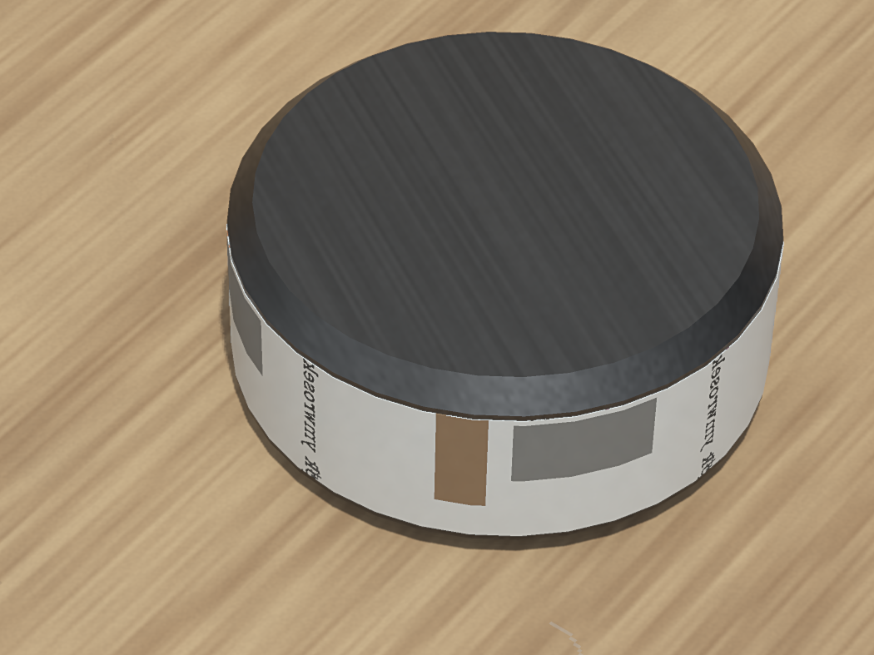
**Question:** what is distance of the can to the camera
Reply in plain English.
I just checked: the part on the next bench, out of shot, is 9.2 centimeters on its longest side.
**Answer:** Roughly 49.6 centimeters.

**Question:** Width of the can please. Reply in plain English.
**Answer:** The can: about 8.2 centimeters.

